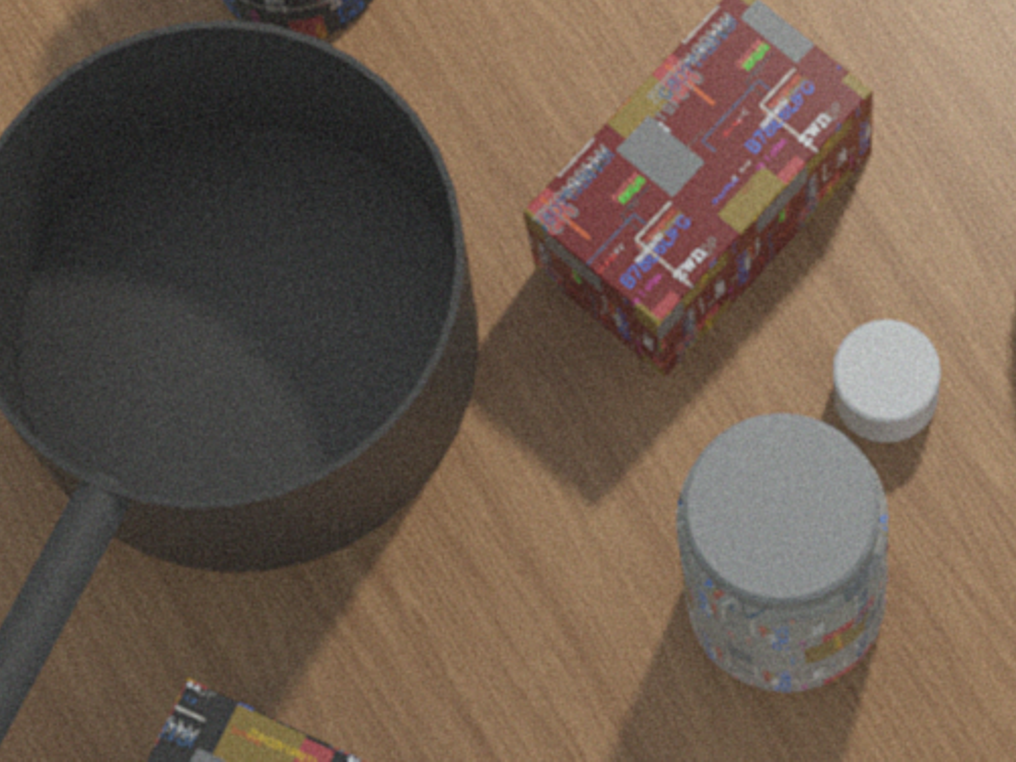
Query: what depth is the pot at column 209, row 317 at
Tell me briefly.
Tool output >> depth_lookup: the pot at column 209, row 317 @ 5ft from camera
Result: 5ft.
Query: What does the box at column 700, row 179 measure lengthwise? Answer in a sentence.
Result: It's 0.4ft long.
